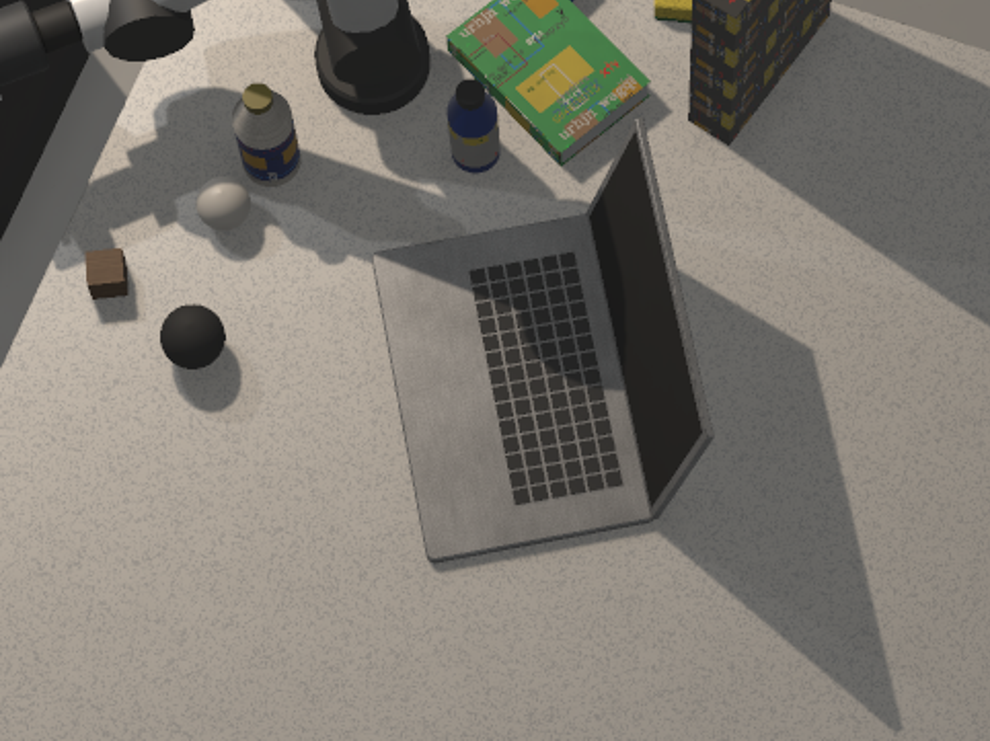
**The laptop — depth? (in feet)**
The depth is 11.7 feet.

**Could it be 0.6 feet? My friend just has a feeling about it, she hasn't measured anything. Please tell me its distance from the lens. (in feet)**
It's roughly 11.7 feet from the lens.

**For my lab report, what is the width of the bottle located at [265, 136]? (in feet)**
Maybe 0.2 feet.

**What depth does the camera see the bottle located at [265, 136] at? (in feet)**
About 11.6 feet.

